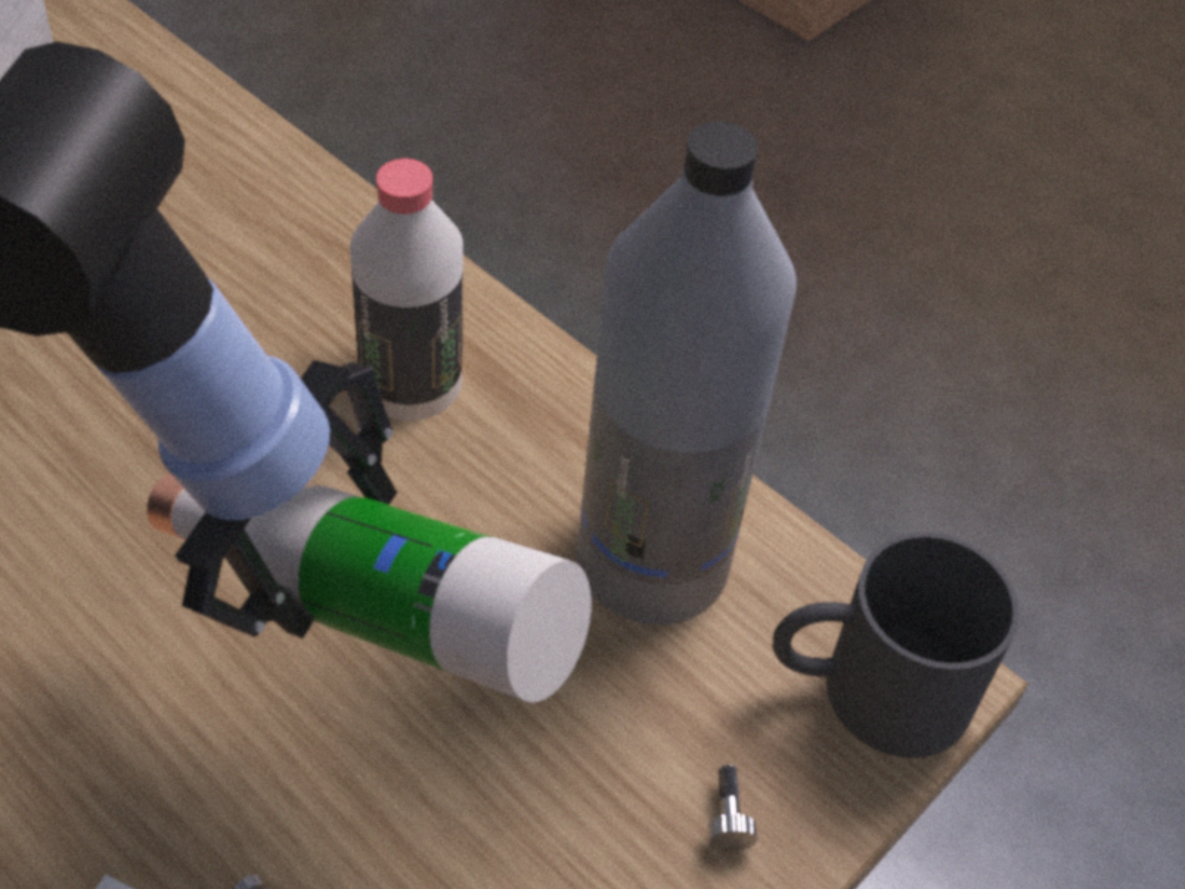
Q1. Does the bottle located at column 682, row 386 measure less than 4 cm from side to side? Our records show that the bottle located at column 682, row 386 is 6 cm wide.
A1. no

